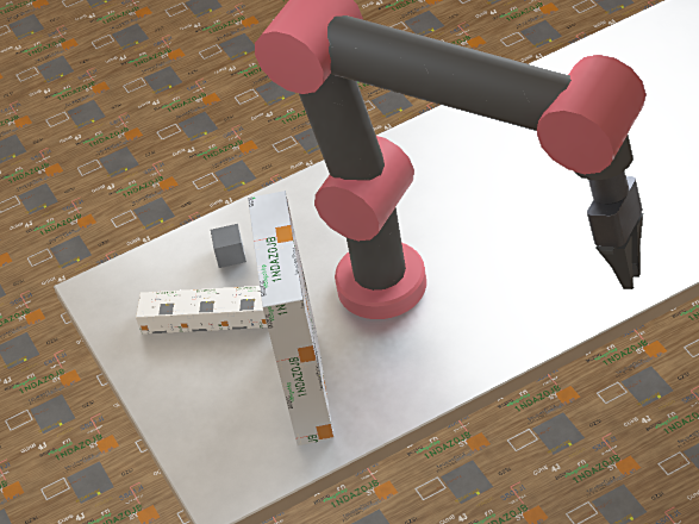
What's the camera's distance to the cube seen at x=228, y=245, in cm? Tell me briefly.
Seen from the camera, the cube seen at x=228, y=245 lies at a depth of 253cm.
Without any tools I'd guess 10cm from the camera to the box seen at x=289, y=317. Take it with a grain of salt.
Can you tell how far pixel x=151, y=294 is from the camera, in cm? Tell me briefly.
Along the camera's viewing axis, pixel x=151, y=294 is 249cm out.
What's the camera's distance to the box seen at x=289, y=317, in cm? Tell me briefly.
The z-distance from the camera to the box seen at x=289, y=317 is 214cm.
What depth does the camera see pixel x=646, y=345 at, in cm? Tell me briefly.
The depth of pixel x=646, y=345 is 343cm.
